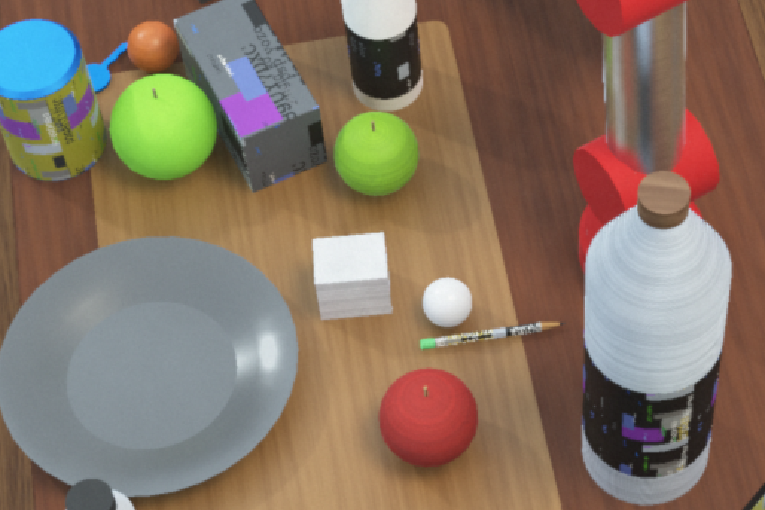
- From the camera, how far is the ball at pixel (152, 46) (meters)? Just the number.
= 1.61
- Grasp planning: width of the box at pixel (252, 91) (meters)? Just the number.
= 0.07
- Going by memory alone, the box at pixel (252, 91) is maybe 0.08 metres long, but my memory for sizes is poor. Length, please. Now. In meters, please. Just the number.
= 0.14
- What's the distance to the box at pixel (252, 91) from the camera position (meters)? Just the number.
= 1.54
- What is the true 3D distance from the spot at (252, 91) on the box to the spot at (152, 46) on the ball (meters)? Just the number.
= 0.12
